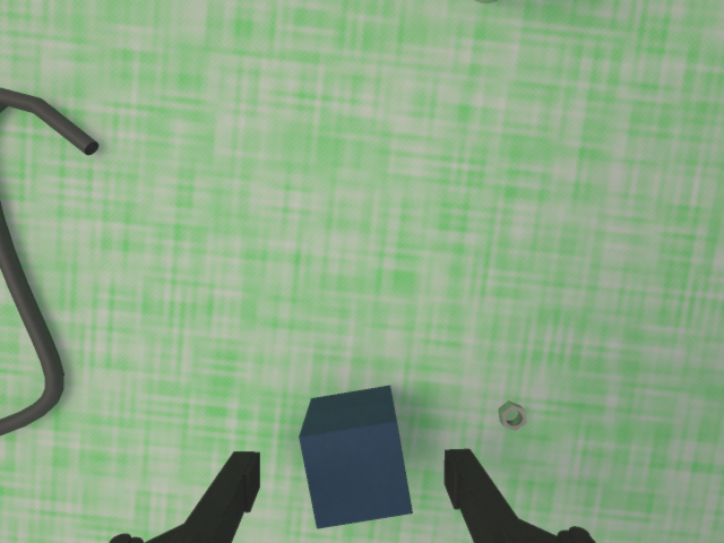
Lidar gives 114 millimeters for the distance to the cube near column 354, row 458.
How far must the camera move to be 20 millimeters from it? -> 94 millimeters
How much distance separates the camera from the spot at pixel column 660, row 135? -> 133 millimeters
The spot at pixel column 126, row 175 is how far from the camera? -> 135 millimeters
